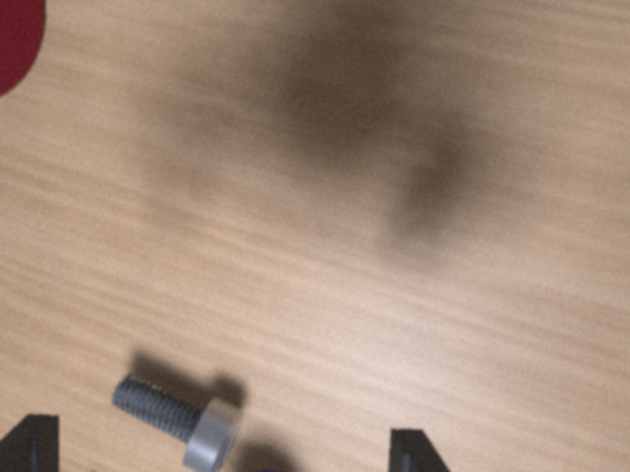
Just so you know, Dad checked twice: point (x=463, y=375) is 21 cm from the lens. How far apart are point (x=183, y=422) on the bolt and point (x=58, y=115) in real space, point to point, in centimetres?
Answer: 15.2 centimeters
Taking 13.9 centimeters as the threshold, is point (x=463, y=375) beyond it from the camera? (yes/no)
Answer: yes
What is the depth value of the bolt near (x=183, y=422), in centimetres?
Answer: 21.1 centimeters
